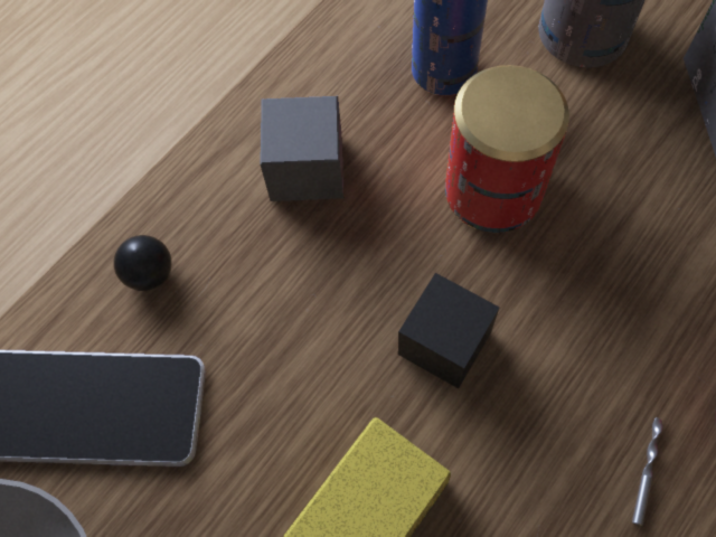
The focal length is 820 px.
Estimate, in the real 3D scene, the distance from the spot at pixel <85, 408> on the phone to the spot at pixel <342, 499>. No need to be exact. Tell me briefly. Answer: ~0.19 metres
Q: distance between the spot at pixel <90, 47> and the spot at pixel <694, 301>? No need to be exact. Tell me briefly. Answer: About 1.21 metres apart.
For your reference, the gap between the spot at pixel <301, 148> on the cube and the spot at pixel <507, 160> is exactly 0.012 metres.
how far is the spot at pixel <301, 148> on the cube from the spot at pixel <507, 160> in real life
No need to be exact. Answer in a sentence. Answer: That 0.012 metres doesn't fit this picture. I'd estimate 0.15 metres.
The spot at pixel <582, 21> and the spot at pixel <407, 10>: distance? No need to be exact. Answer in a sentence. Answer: It's about 0.15 metres.
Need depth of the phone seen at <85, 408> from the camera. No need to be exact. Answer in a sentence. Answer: I'd estimate 0.56 metres.
